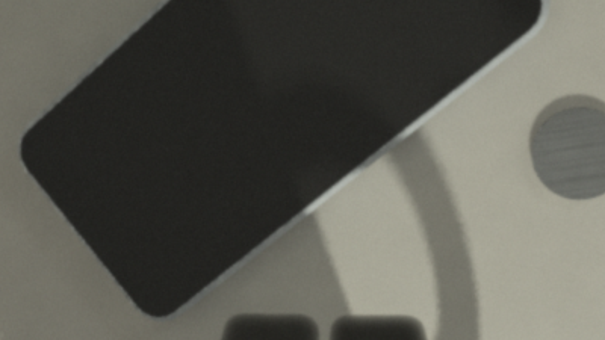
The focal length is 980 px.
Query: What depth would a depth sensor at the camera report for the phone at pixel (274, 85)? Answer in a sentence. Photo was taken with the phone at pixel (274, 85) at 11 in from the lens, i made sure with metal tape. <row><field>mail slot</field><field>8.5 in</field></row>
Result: The distance from the camera to the phone at pixel (274, 85) is 11 in.
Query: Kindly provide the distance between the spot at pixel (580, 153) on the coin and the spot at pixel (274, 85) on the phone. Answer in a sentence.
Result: From the spot at pixel (580, 153) on the coin to the spot at pixel (274, 85) on the phone it is 3.4 in.
